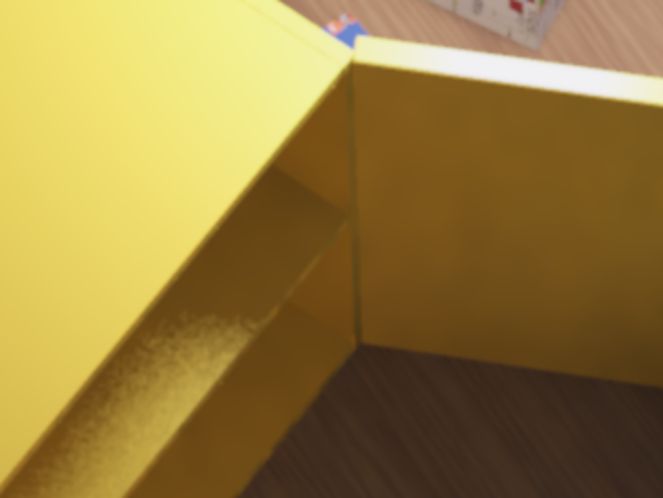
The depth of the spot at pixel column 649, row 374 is 7.4 feet.
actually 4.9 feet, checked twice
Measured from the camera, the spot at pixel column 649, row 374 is 4.9 feet away.
